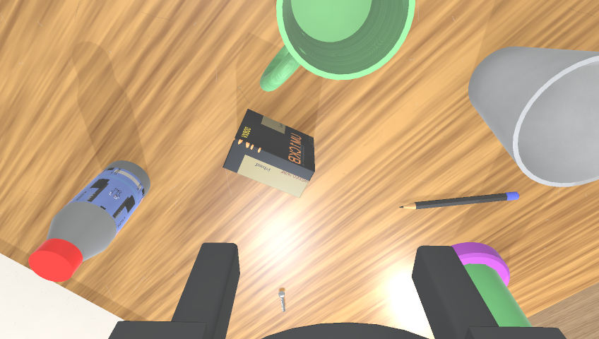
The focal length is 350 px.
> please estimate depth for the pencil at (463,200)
about 13.7 in
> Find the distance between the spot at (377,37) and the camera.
about 8.5 in
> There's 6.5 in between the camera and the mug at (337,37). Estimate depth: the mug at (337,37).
6.5 in
